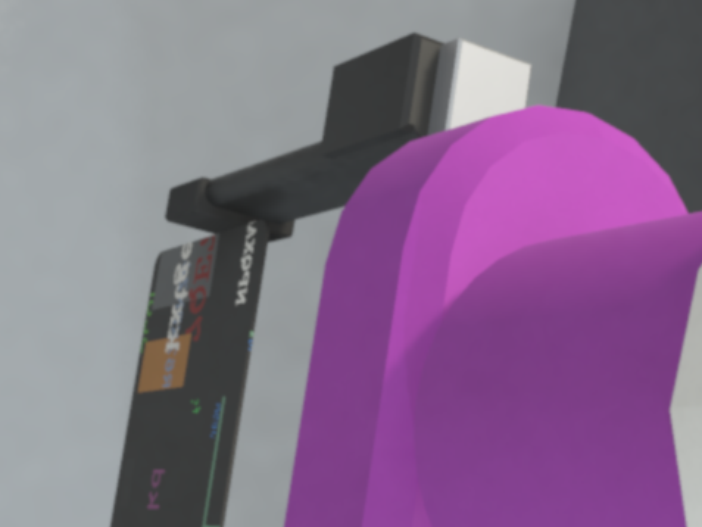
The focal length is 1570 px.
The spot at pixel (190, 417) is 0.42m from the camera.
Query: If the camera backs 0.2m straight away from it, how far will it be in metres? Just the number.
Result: 0.62
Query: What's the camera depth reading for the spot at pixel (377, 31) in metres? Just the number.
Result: 2.354
